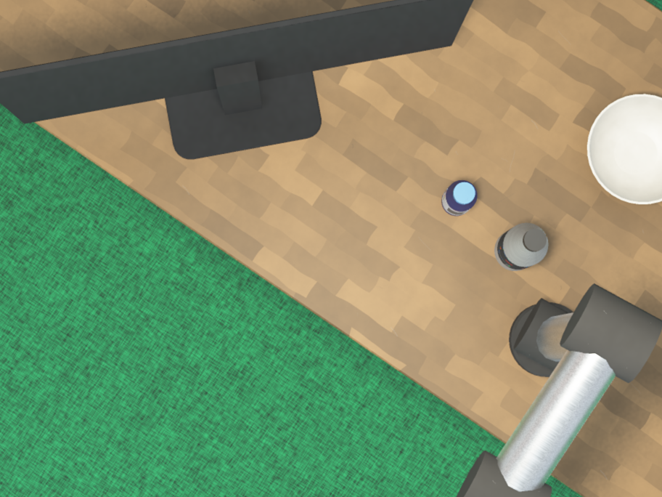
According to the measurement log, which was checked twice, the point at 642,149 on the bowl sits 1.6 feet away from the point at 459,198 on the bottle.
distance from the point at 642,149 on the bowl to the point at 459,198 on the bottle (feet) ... 1.6
